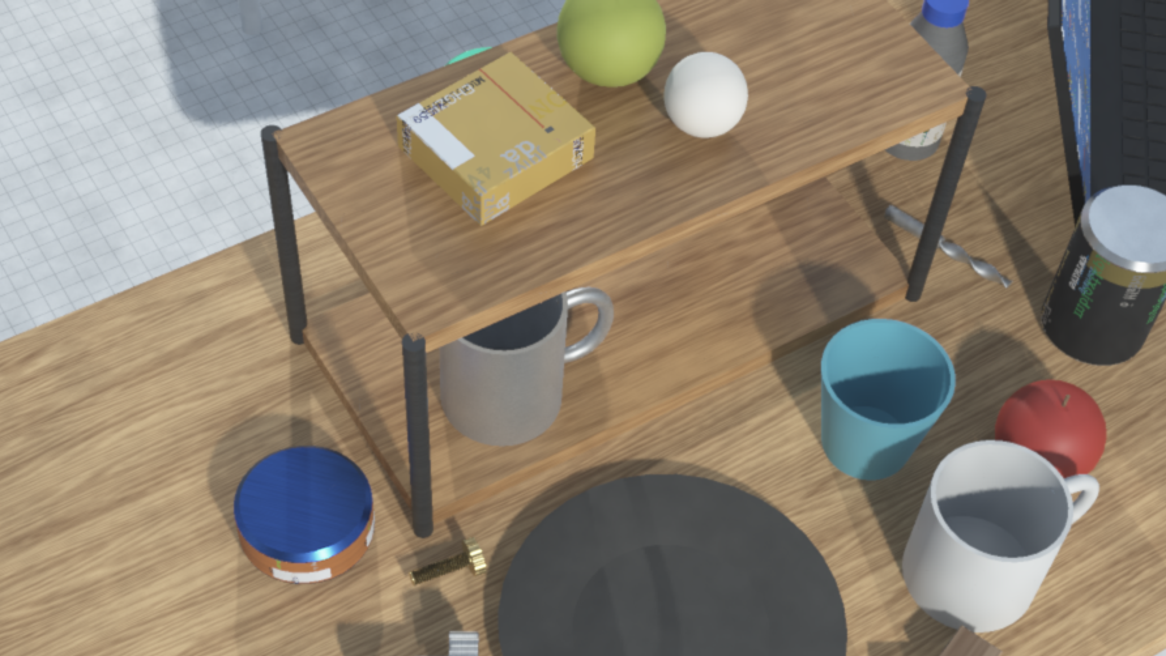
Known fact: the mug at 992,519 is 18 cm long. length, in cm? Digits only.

18

